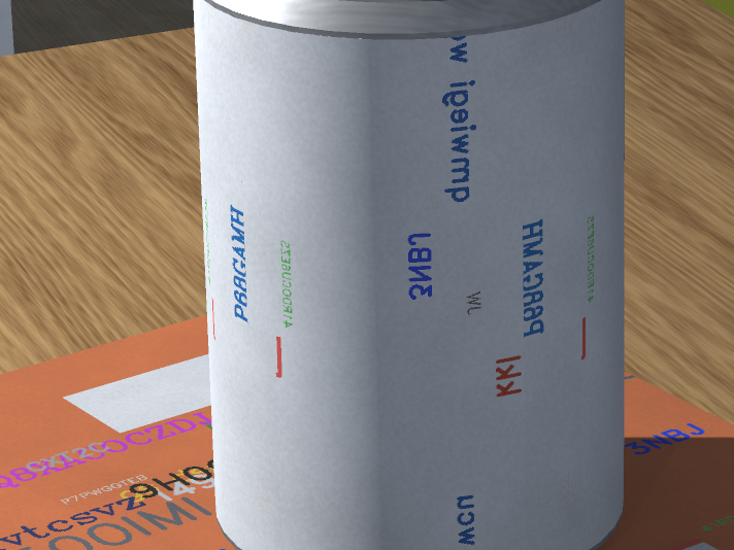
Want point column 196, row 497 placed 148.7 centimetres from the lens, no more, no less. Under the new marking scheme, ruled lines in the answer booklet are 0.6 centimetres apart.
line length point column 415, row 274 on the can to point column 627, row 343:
22.5 centimetres
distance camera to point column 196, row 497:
66.1 centimetres
